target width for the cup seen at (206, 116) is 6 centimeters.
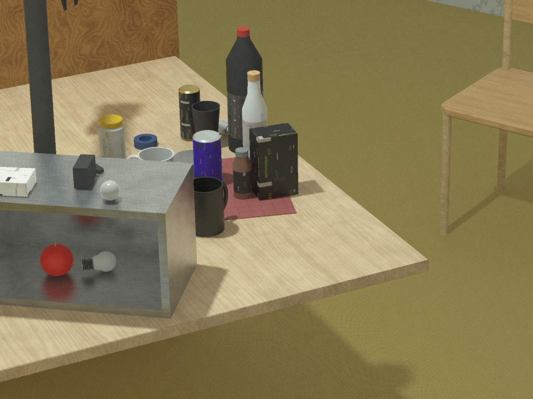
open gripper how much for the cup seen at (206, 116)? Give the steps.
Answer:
Distance from the camera ≈ 417.8 cm
Edge pixels: (193, 117), (218, 116)
Size in pixels = sqrt((218 - 193)^2 + (117 - 116)^2) = 25 px
Focal length ≈ 1710 px
Physical size = distance from the camera * size in pixels / focal length = 417.8 * 25 / 1710 = 6.1 cm
